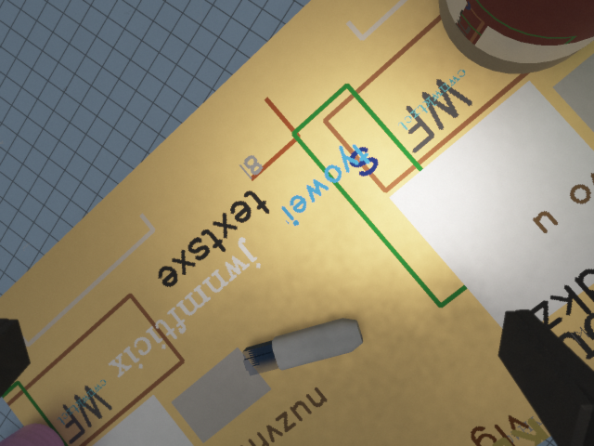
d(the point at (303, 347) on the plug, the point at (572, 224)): 126mm
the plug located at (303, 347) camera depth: 196mm
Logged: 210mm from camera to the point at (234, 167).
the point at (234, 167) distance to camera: 210mm
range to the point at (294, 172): 205mm
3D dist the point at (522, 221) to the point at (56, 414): 249mm
